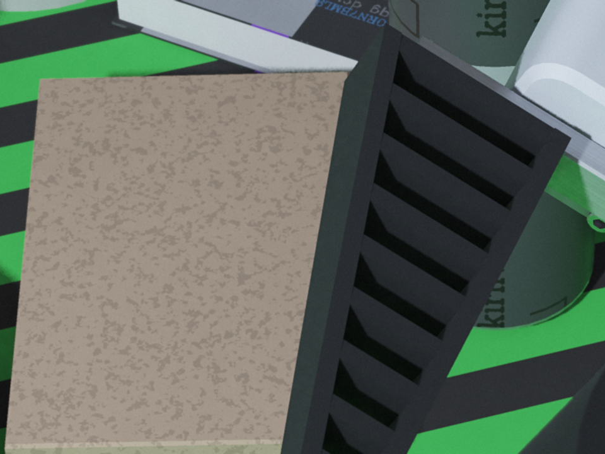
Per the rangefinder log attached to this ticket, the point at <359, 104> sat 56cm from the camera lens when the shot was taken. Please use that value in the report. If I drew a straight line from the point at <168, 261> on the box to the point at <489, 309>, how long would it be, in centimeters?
8.5cm

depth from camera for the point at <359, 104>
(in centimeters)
56cm

